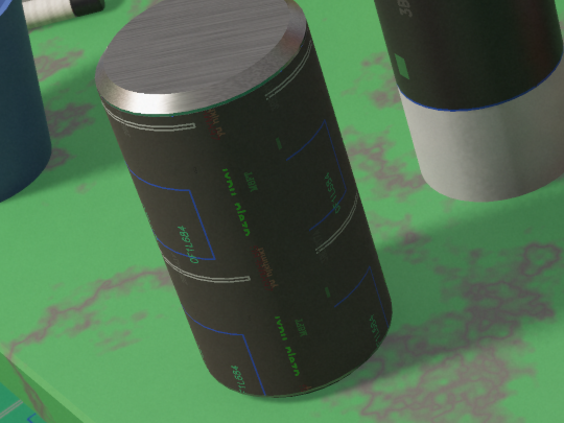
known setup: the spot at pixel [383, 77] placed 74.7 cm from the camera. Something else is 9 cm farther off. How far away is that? It works out to 83.7 cm.
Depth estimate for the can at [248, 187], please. Depth: 55.2 cm.
